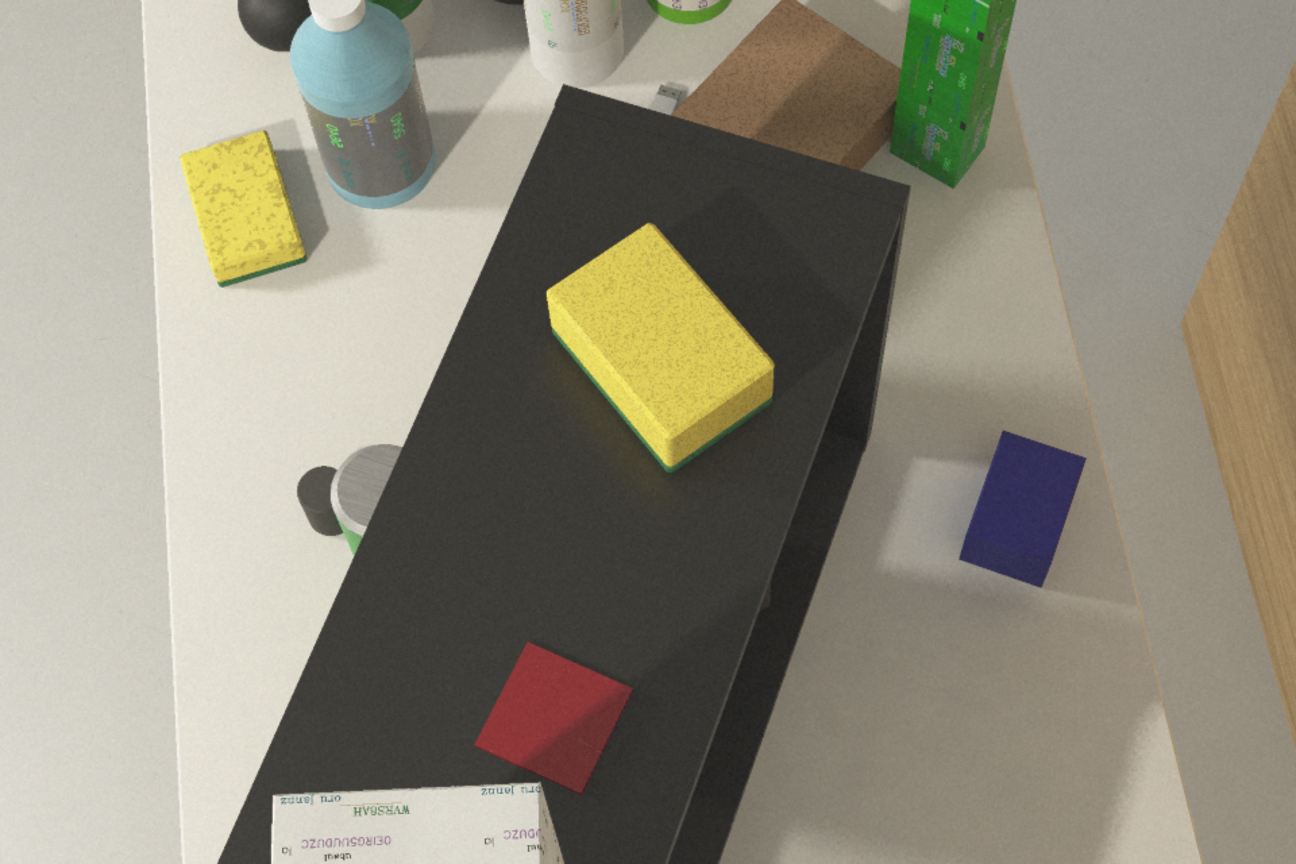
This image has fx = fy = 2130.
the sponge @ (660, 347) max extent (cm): 10
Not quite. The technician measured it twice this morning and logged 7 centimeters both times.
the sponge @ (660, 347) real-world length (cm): 7
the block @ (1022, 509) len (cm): 6
